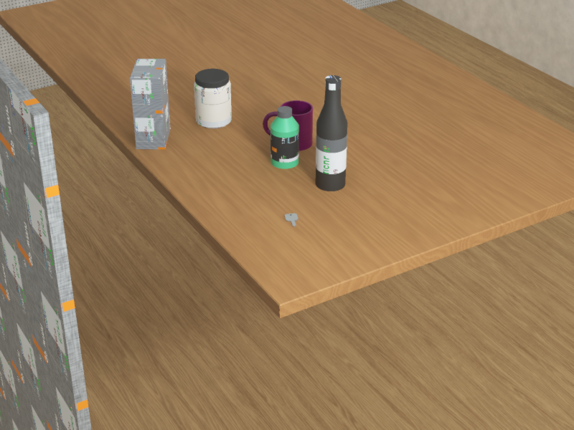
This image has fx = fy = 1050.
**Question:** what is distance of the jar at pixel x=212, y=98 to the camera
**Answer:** 2.25 meters.

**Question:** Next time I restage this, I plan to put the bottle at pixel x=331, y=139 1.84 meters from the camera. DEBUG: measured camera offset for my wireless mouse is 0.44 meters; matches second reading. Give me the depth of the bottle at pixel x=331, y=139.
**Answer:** 2.01 meters.

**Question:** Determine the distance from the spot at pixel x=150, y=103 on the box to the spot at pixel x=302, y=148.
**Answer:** 0.33 meters.

